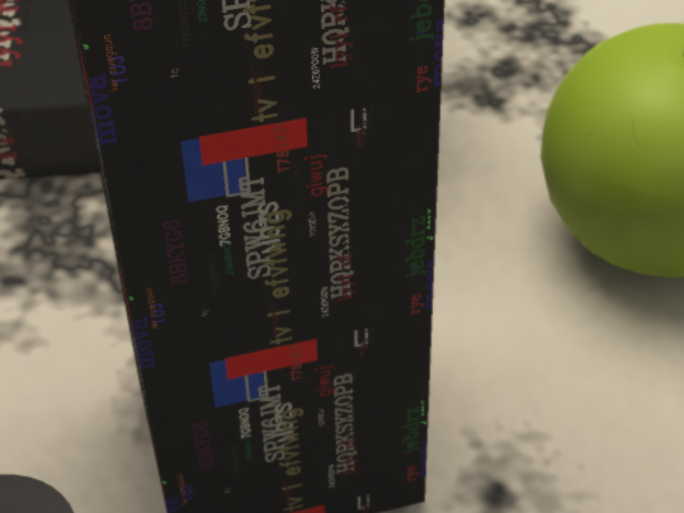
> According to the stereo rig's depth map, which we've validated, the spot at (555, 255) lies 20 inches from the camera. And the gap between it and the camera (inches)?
20
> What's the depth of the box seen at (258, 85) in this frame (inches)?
12.1
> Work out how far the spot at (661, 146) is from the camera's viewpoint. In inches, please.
17.5
